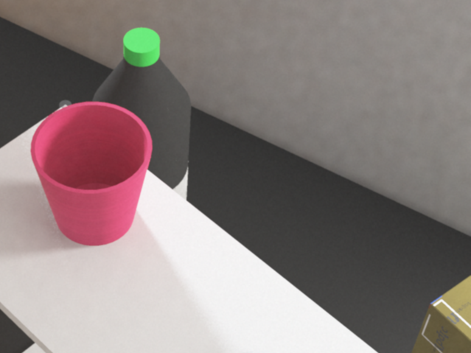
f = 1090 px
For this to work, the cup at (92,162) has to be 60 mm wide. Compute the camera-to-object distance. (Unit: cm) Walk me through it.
Physical size ≈ 7.7 cm
Endpoints: (31, 156), (142, 186)
Size in pixels = √((142 - 31)² + (186 - 156)²) = 115 px
Distance from the camera = focal length × physical size / size in pixels = 1090 × 7.7 / 115 = 73.0 cm
